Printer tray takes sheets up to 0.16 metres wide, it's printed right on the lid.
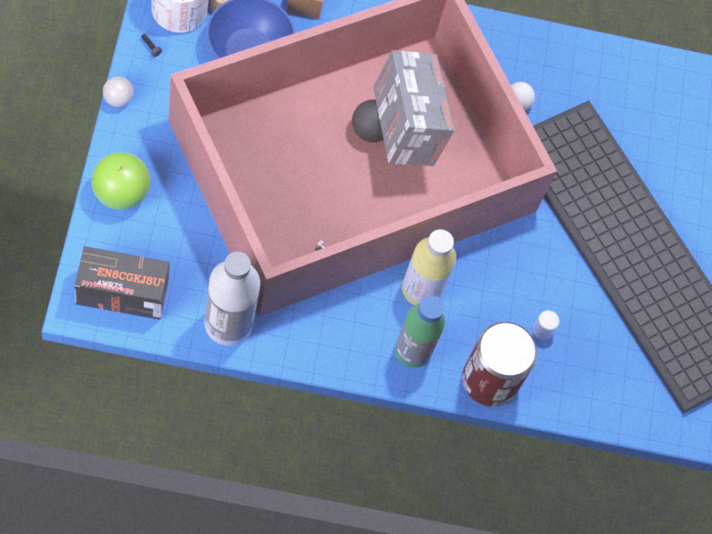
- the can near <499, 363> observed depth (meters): 2.1
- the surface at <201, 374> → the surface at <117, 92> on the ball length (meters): 0.9
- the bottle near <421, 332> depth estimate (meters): 2.1
